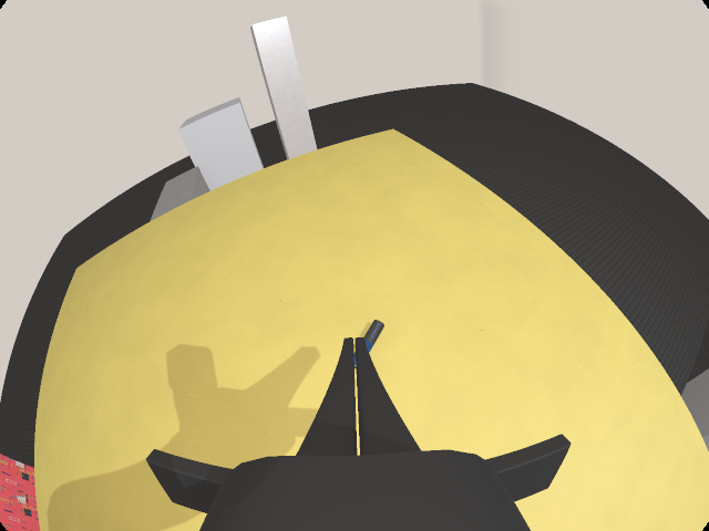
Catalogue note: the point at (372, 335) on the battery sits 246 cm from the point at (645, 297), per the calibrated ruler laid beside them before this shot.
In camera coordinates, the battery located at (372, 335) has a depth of 27 cm.
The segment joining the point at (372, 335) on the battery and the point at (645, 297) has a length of 246 cm.
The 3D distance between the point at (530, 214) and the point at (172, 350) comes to 252 cm.
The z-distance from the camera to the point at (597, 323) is 23 cm.
